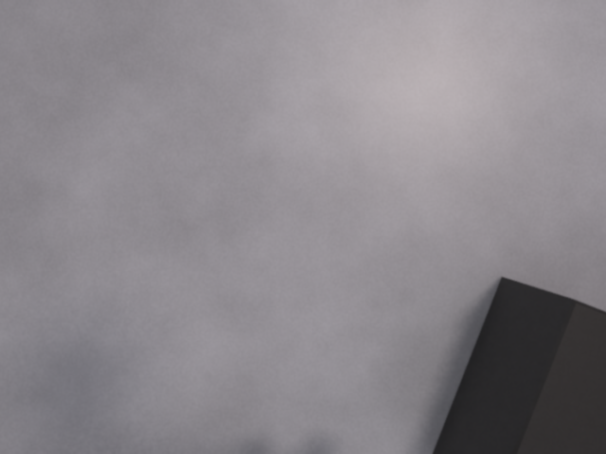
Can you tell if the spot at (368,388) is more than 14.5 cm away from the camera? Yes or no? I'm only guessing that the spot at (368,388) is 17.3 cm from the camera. Yes.
